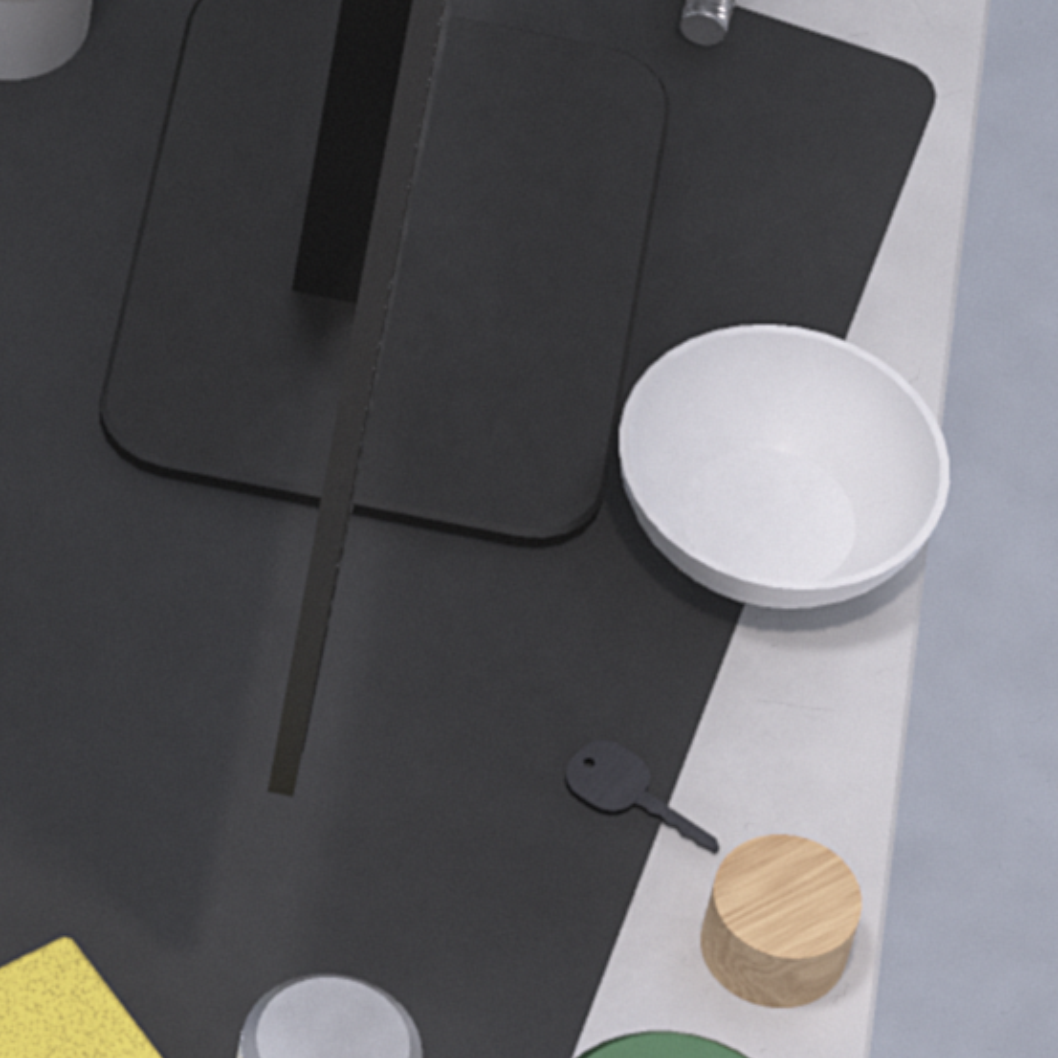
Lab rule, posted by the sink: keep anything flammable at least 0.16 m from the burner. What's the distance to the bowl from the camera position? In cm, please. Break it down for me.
Physical span: about 10.9 cm
Edge pixels: (620, 466), (947, 466)
Span in pixels = 947 - 620 = 327 px
Focal length: about 7420 px
Distance = focal length * physical span / span in pixels = 7420 * 10.9 / 327 = 247.3 cm
